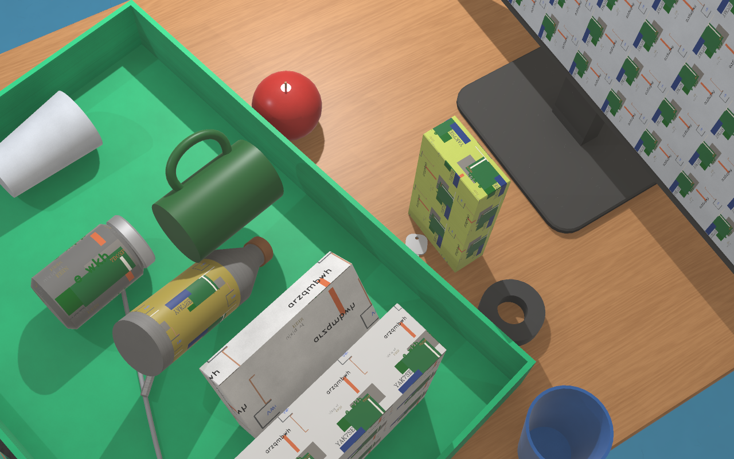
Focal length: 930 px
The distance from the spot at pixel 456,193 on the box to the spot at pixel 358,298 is 5.6in.
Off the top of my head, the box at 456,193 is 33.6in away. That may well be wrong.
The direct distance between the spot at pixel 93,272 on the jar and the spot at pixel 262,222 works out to 7.7in.
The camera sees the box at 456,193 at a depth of 34.9in.
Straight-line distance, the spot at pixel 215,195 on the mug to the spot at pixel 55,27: 60.1in.
